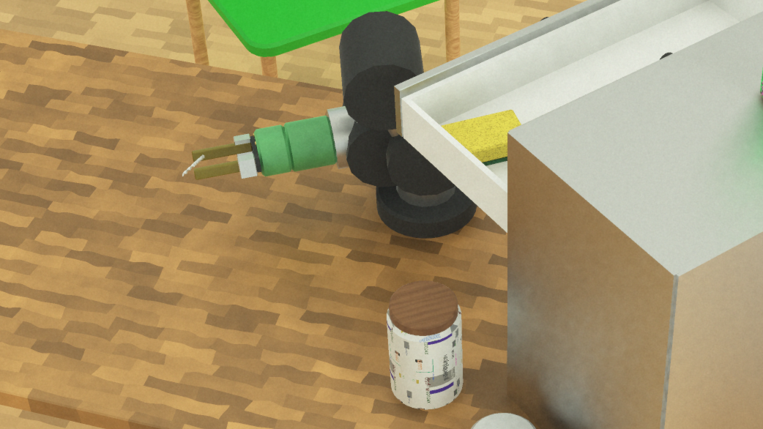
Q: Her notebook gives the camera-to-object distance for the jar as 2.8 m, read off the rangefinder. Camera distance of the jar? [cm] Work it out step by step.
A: Depth = 280.0 cm, as given
No estimate is needed, so the answer is 280.0 cm.
